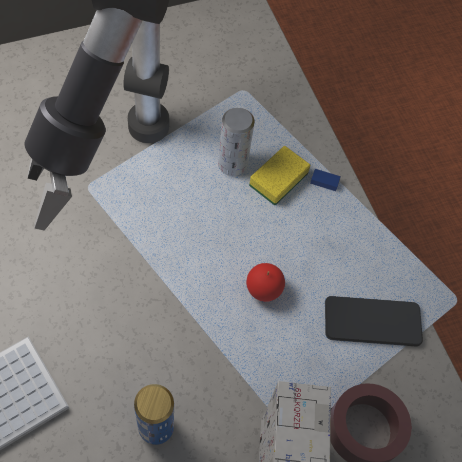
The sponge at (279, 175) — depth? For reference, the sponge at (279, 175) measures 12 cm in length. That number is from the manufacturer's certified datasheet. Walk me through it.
Physical size: about 12.0 cm (as stated)
Edges: (259, 194), (298, 156)
Size in the image = sqrt((298 - 259)^2 + (194 - 156)^2) = 54 px
Focal length: about 730 px
Distance from the camera = focal length * physical size / size in the image = 730 * 12.0 / 54 = 162.2 cm
